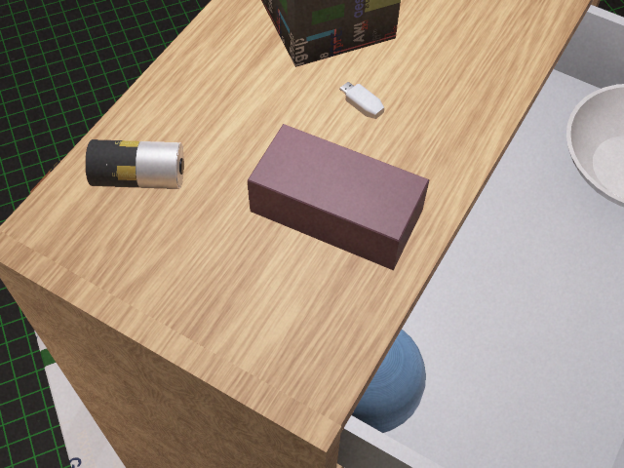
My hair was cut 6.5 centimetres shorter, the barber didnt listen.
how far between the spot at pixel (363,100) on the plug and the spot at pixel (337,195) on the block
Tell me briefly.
They're about 8.8 centimetres apart.
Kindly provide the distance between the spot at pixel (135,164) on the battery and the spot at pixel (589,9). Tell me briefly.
I get 35 centimetres.
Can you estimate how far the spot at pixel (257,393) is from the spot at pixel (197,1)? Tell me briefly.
Around 204.4 centimetres, point to point.
